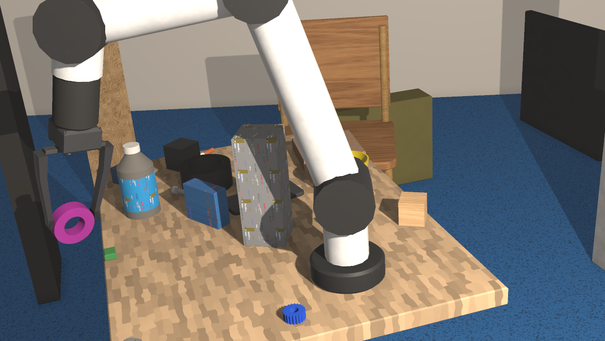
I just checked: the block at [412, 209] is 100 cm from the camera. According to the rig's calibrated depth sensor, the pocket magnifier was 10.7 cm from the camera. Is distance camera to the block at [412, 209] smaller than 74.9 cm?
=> nope
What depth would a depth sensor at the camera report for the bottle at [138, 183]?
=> 107.4 cm
